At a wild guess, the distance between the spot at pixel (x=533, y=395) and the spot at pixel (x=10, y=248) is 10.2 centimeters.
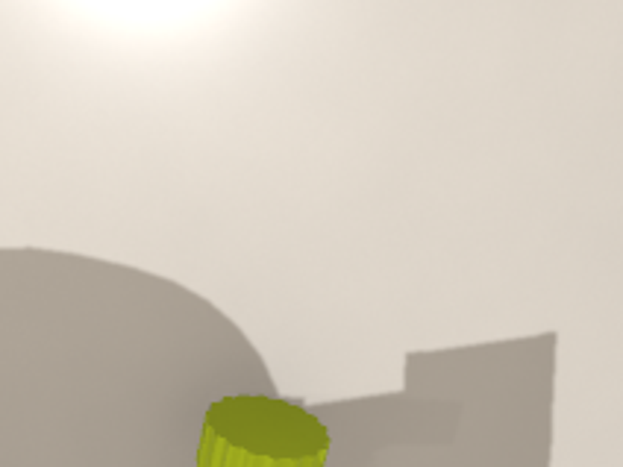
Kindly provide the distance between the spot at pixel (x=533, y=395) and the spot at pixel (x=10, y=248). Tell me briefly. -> Approximately 9.2 centimeters.
